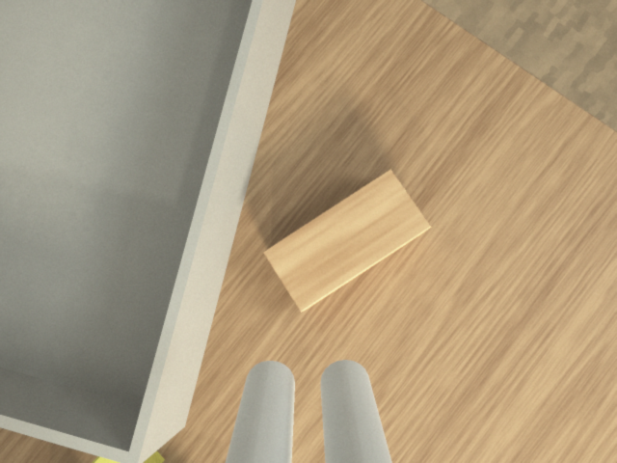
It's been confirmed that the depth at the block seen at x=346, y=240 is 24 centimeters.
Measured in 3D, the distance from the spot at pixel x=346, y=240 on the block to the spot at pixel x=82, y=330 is 16.5 centimeters.
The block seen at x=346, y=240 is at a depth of 24 centimeters.
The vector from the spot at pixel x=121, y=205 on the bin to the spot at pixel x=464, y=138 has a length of 21.1 centimeters.
